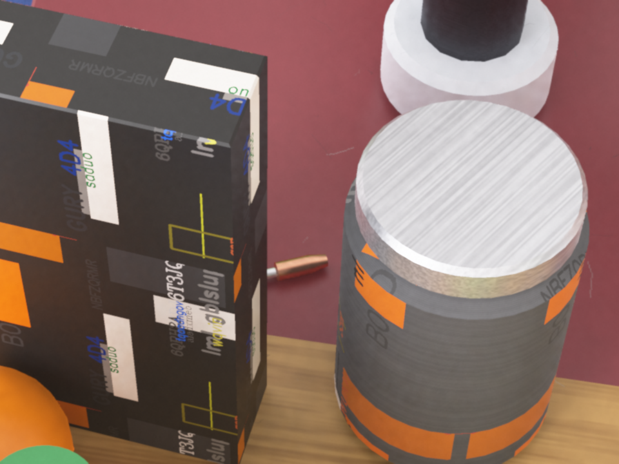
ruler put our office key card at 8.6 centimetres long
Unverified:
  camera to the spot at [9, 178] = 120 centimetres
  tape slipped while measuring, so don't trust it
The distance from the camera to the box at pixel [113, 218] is 51.4 centimetres.
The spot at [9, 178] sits 51.3 centimetres from the camera.
